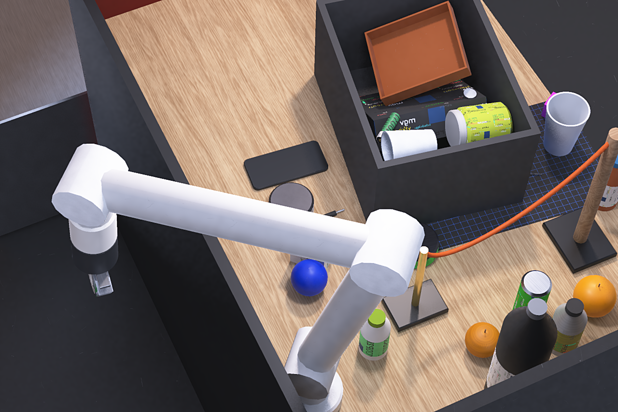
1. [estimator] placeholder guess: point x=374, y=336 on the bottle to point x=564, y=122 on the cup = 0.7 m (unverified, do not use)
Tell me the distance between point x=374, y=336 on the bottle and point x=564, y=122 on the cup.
Somewhere around 0.6 m.
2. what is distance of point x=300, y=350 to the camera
Maybe 2.1 m.
